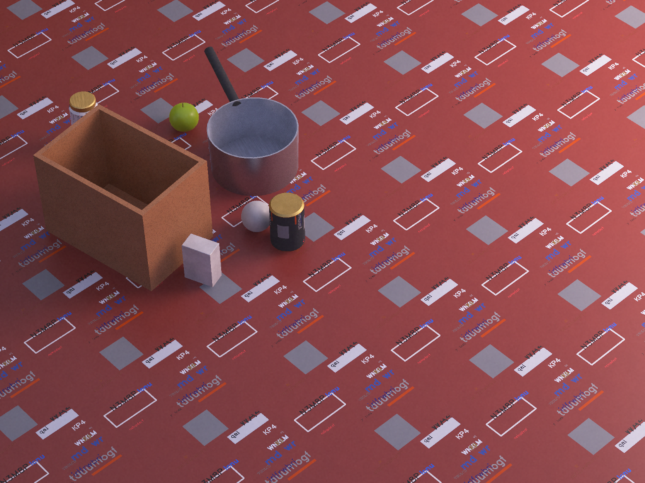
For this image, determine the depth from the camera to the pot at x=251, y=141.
Approximately 4.1 m.
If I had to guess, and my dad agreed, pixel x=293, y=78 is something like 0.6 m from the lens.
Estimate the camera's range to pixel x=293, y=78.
Approximately 4.2 m.
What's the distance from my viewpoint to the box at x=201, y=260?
Approximately 3.7 m.
